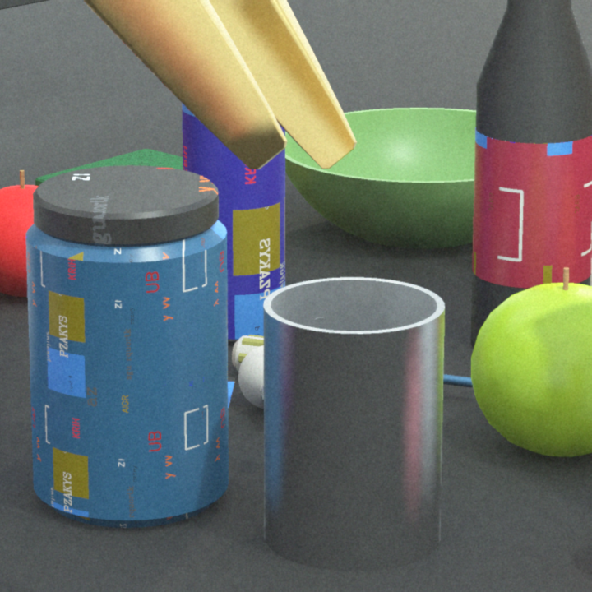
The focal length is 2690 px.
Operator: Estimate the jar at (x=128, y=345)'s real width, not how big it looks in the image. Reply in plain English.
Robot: The width of the jar at (x=128, y=345) is 86 mm.
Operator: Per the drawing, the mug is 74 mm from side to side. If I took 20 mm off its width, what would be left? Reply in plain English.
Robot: Going by the figure you gave, it's 54 mm.
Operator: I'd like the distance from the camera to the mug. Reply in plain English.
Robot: The mug is at a depth of 1105 mm.
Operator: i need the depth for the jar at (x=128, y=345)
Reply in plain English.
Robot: The jar at (x=128, y=345) sits 1143 mm from the camera.
